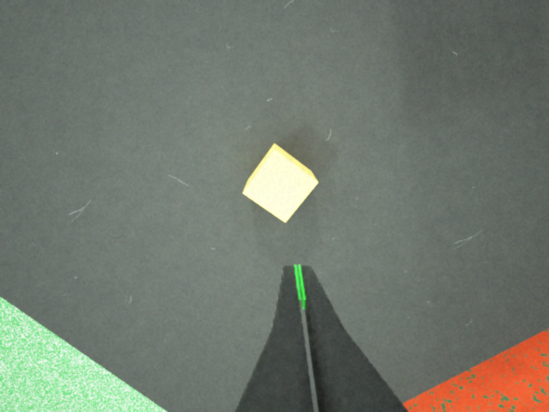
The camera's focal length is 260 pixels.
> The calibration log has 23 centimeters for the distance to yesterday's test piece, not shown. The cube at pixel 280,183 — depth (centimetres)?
21.8 cm.
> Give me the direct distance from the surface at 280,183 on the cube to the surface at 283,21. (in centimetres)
13.6 cm.
